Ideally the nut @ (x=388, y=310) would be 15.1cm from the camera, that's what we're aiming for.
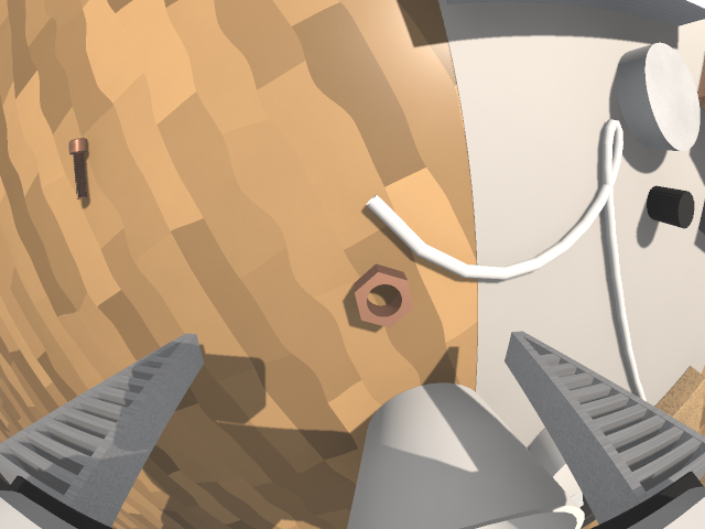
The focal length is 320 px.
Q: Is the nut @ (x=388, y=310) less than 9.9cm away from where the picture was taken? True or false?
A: False.
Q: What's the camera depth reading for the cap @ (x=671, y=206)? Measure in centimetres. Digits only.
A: 9.4
